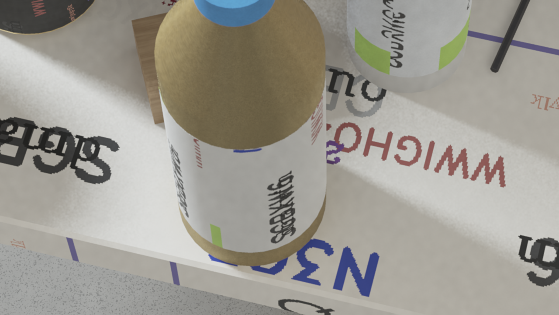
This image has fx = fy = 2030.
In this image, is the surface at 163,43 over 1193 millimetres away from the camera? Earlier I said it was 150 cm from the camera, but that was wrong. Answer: nope
